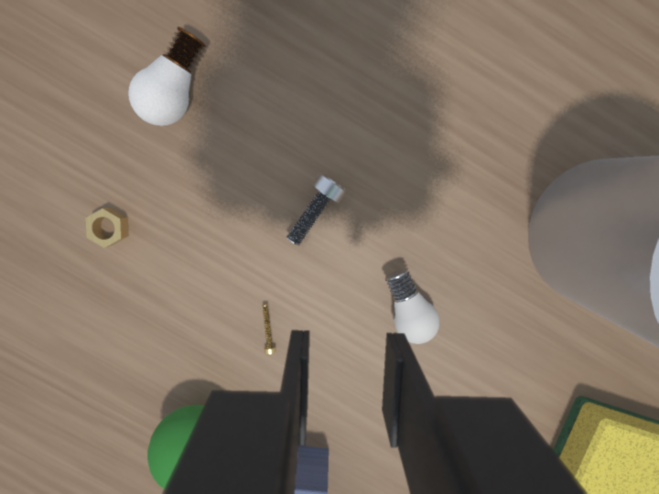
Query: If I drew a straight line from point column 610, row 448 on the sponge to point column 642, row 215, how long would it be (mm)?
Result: 126 millimeters
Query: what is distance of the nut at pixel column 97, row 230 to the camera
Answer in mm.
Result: 222 millimeters
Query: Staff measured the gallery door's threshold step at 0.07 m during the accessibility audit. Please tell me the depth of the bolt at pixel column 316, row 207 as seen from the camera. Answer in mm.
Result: 212 millimeters
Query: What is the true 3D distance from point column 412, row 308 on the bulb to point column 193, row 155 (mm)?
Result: 124 millimeters
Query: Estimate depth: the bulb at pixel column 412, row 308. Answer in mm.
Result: 211 millimeters
